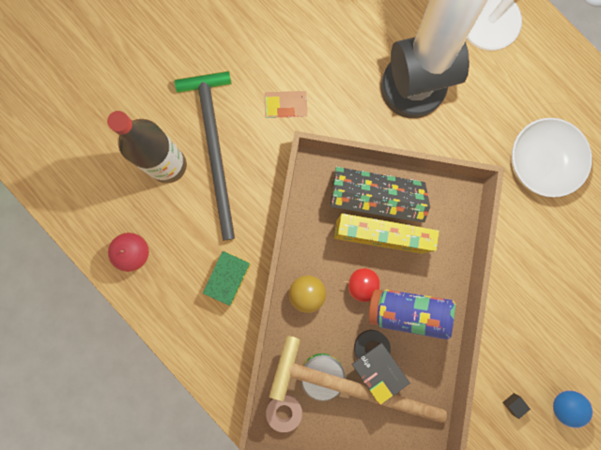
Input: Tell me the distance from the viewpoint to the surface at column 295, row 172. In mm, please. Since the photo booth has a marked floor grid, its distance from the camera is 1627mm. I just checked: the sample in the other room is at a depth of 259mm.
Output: 1627
